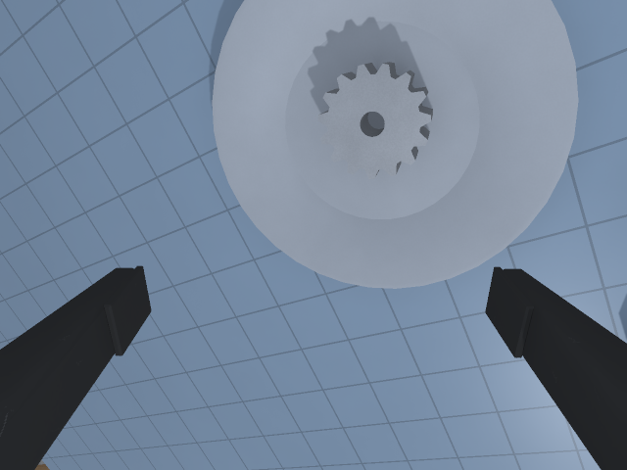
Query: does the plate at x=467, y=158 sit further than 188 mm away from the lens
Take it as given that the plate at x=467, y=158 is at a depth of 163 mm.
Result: no
